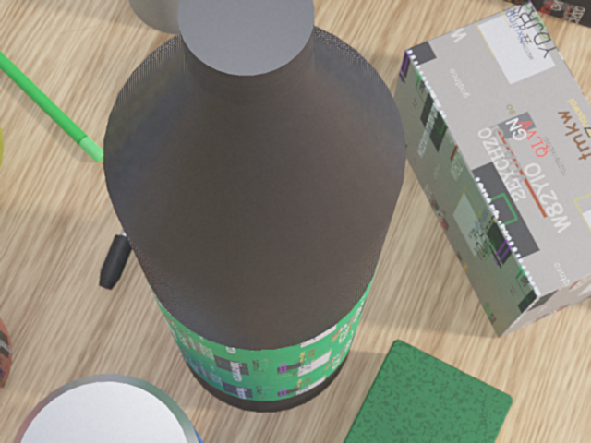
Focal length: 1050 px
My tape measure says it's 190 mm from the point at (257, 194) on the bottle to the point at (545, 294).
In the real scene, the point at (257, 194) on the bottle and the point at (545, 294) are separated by 190 mm, point to point.
